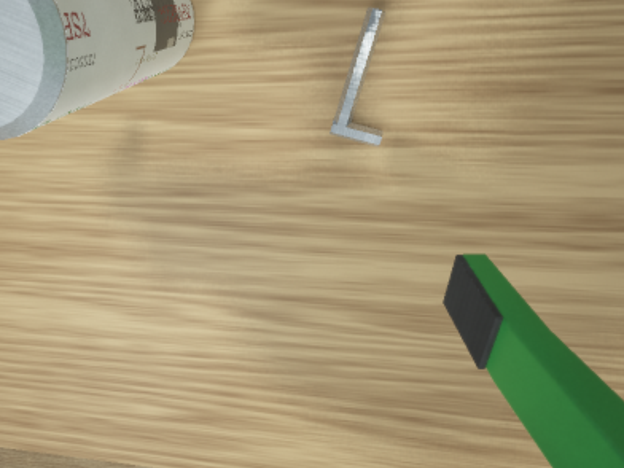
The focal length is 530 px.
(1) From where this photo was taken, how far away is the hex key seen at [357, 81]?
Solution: About 244 millimeters
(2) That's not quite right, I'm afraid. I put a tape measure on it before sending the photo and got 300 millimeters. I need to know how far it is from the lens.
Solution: 300 millimeters
